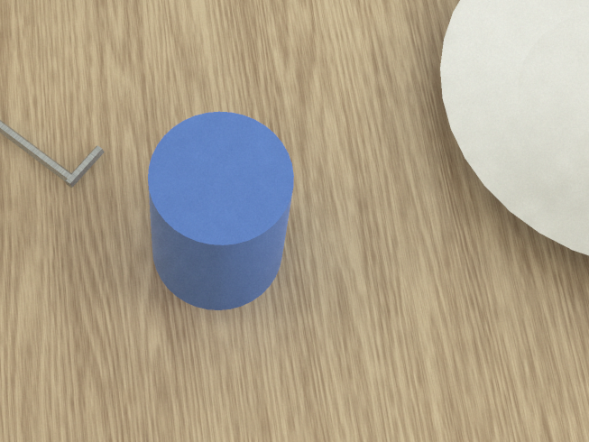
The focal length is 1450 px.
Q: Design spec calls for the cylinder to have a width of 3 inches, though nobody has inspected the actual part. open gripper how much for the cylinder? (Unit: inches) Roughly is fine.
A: 2 inches
